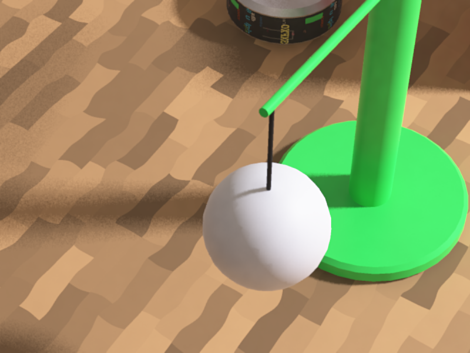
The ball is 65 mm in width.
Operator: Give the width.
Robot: The ball has a width of 65 mm.
